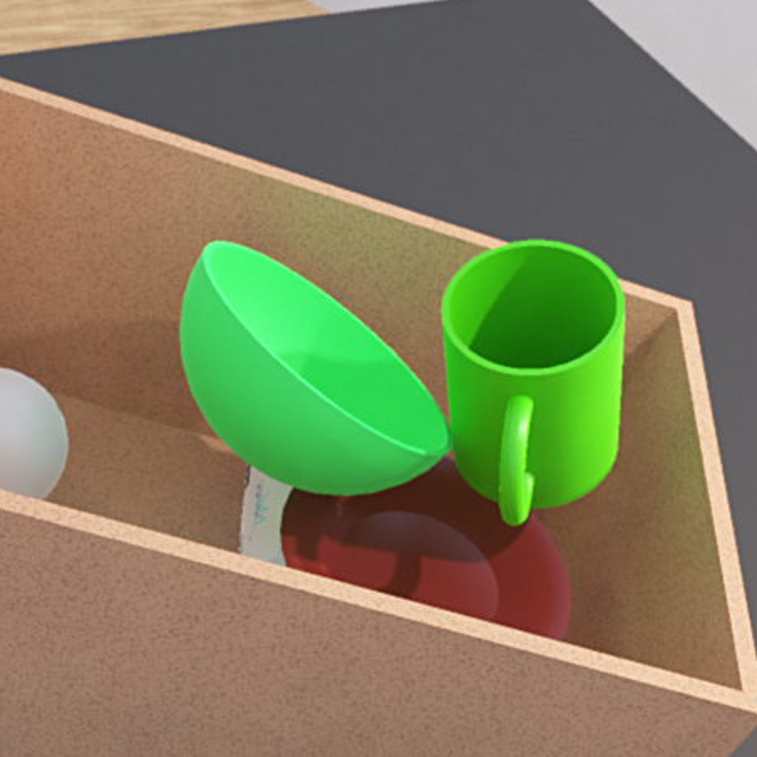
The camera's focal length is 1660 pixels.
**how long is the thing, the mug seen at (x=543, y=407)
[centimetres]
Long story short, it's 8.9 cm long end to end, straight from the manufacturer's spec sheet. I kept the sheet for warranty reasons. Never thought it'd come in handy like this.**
8.9 cm

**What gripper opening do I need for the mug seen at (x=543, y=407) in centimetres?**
Approx. 5.5 cm

